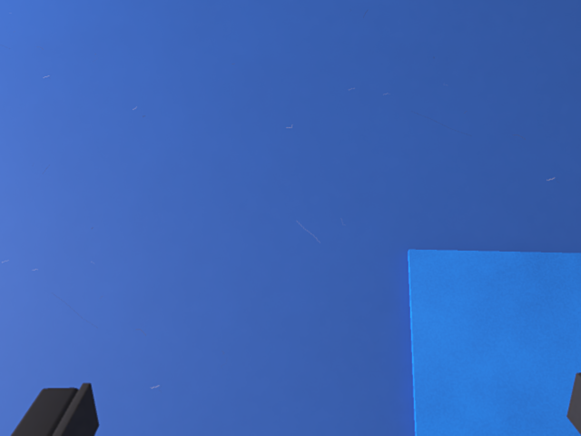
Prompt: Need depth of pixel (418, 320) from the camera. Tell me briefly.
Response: The camera is separated from pixel (418, 320) by 0.191 meters.

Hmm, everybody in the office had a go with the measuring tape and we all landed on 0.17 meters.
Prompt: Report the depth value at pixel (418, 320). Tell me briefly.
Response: Relative to the camera, pixel (418, 320) sits at a depth of 0.17 meters.

